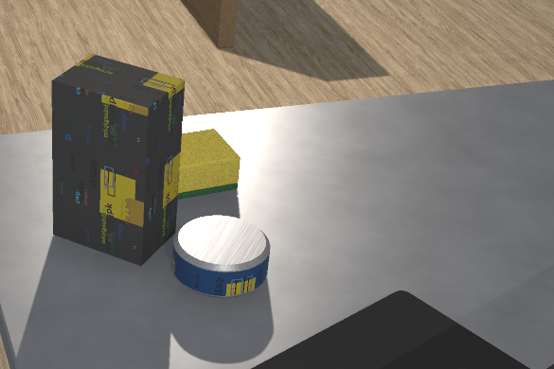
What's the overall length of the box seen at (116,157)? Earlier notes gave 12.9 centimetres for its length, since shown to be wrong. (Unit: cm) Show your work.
Distance from the camera ≈ 101.3 cm
Opposite edges: (108, 254), (119, 62)
Span in the image = √((119 - 108)² + (254 - 62)²) = 192 px
Focal length ≈ 1150 px
Physical span = distance from the camera · span in the image / focal length = 101.3 · 192 / 1150 = 16.9 cm
